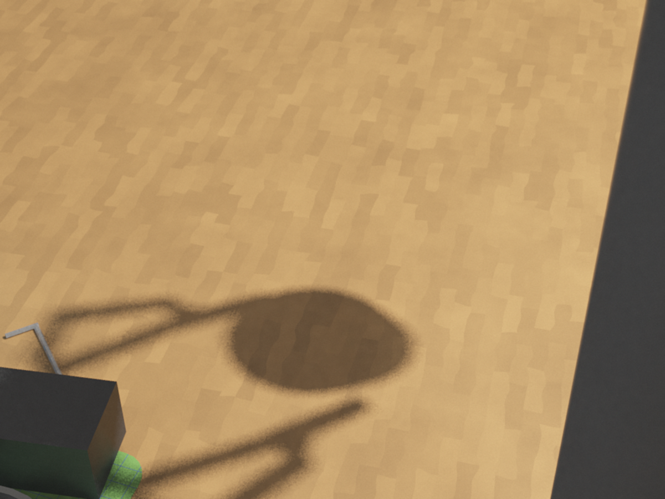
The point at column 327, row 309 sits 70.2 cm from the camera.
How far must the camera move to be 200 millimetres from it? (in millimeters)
502

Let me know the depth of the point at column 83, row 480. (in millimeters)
580

